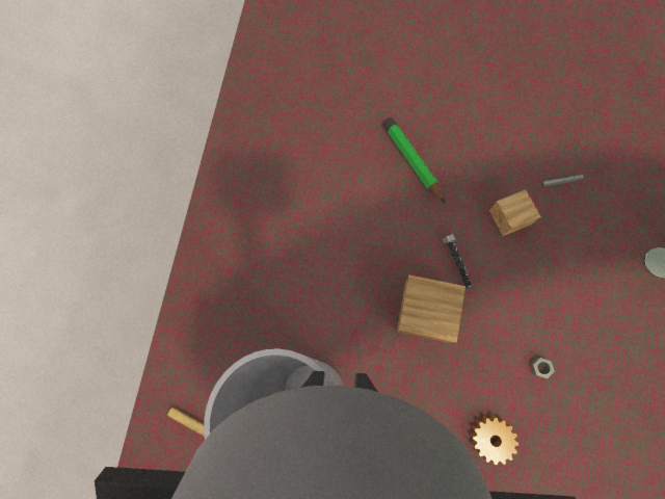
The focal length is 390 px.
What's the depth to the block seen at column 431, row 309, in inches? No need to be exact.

Roughly 10 inches

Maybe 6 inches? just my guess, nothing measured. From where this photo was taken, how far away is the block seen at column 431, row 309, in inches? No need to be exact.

Roughly 10 inches

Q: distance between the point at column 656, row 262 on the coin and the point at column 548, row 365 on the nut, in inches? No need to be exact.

Roughly 5 inches

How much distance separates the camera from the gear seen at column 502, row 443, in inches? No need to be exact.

Roughly 10 inches

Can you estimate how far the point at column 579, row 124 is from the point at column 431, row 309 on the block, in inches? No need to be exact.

Roughly 8 inches

